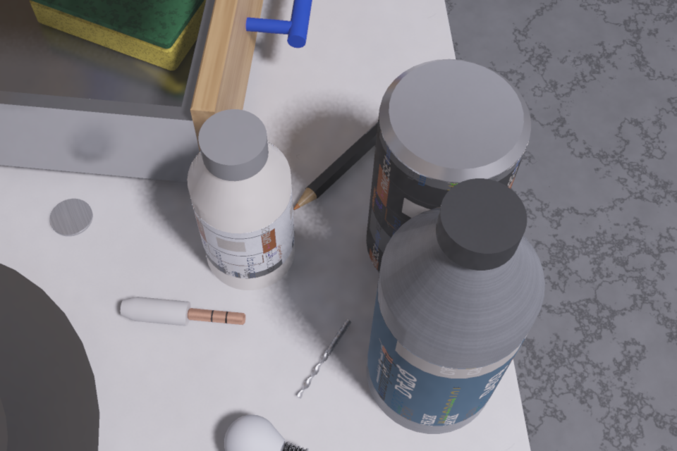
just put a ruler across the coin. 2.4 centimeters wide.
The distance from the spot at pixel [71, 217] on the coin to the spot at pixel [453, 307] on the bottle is 25.7 centimeters.
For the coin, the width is 2.4 centimeters.
